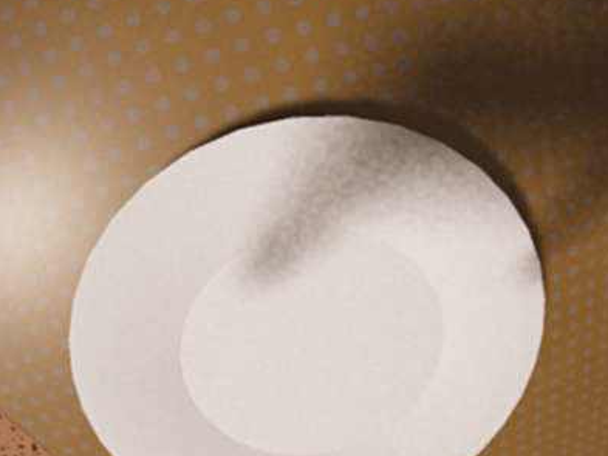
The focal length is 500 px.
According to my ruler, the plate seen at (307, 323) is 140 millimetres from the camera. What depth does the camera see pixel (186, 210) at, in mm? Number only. 118
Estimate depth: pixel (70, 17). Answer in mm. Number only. 107
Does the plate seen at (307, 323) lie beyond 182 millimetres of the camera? No.
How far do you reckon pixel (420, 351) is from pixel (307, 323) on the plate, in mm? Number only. 38
